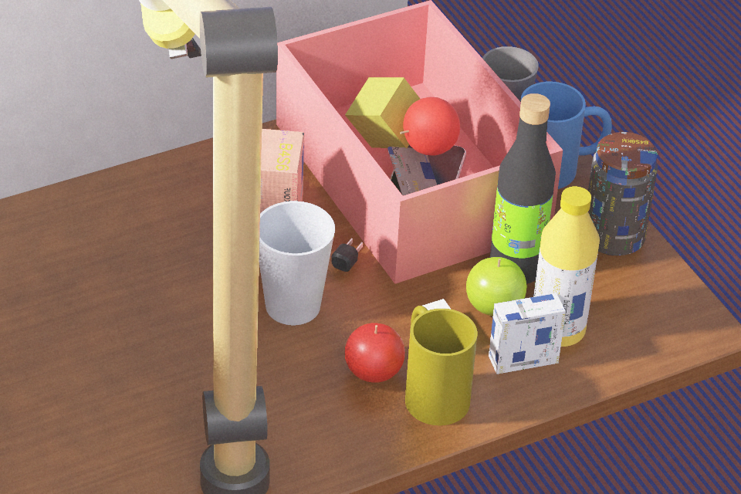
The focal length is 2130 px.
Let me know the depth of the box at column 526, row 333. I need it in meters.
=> 2.2
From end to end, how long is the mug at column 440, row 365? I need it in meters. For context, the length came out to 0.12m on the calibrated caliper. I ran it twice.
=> 0.12
